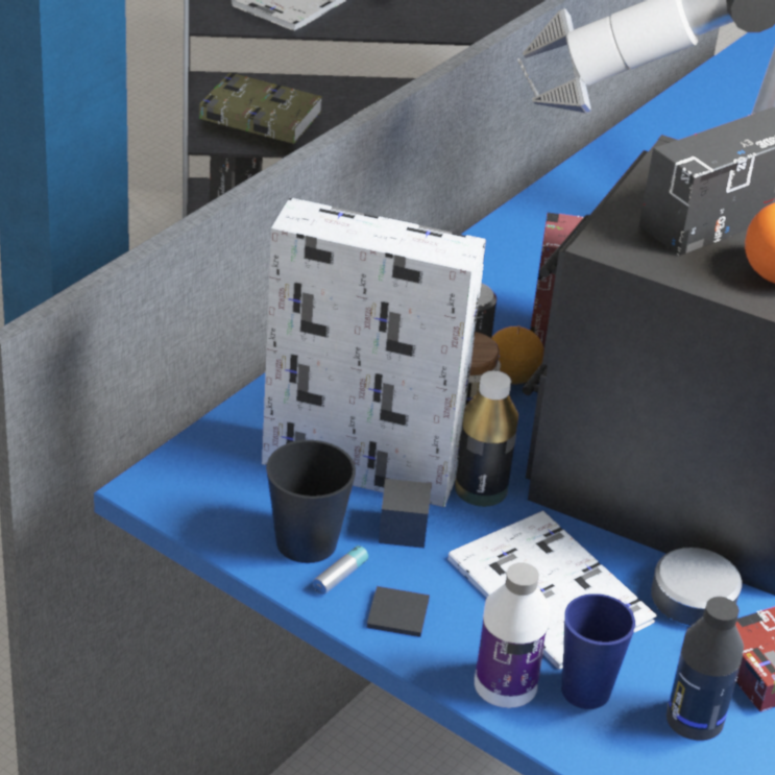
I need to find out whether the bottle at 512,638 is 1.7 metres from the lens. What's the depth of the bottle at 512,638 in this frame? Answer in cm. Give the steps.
Real size ≈ 5.9 cm
Opposite edges: (481, 630), (545, 639)
Apparent size = √((545 - 481)² + (639 - 630)²) = 65 px
Focal length ≈ 1970 px
Distance from the camera = focal length · real size / apparent size = 1970 · 5.9 / 65 = 178.8 cm
